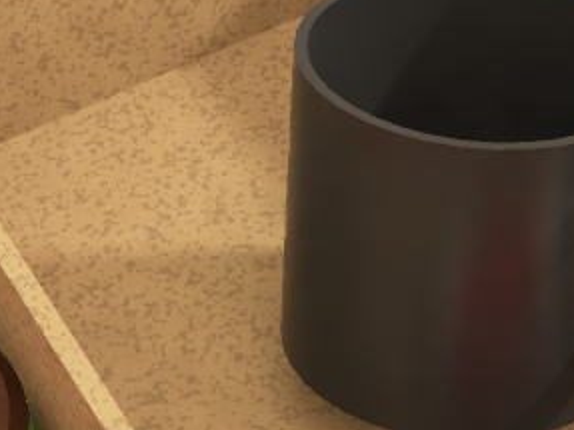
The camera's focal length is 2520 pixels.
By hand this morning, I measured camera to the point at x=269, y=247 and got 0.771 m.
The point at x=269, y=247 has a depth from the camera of 0.771 m.
